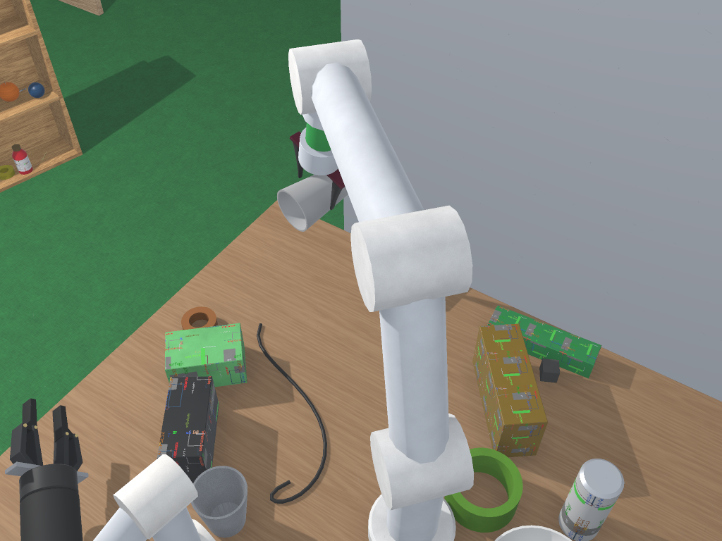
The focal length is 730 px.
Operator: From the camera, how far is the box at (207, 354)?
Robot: 109.7cm
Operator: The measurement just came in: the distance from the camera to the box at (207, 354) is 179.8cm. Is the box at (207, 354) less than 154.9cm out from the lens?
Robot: no
